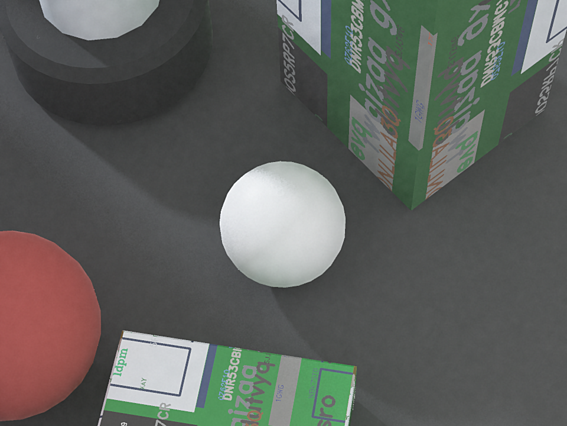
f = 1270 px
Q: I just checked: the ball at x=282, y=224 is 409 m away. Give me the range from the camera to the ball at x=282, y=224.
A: It looks closer to 409 millimeters, so I'd double-check that 409 m.
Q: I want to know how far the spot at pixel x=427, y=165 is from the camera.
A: 435 millimeters
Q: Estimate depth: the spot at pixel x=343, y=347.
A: 431 millimeters
